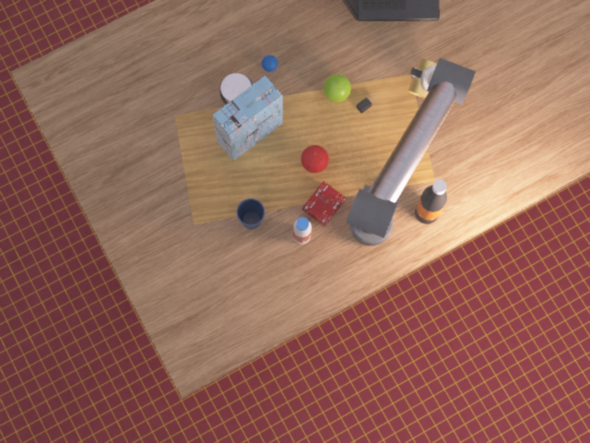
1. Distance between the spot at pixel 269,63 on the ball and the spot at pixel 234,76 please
approximately 0.09 m
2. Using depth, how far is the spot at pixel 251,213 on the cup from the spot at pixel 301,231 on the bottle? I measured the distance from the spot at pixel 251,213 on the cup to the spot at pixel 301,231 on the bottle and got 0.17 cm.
It looks closer to 0.17 m, so I'd double-check that 0.17 cm.
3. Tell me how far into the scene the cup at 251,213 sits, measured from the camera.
approximately 2.66 m
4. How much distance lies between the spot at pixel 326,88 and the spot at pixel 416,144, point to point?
approximately 0.44 m
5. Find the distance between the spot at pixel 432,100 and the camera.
approximately 2.38 m
